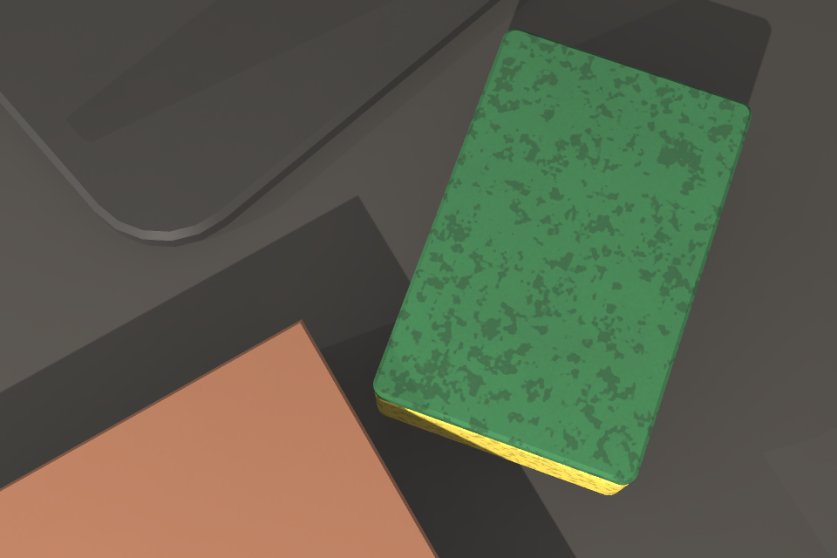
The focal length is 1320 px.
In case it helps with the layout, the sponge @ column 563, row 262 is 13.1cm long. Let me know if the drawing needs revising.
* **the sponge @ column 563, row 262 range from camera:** 40.5cm.
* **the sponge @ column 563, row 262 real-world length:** 13.1cm.
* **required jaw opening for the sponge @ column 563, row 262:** 8.3cm.
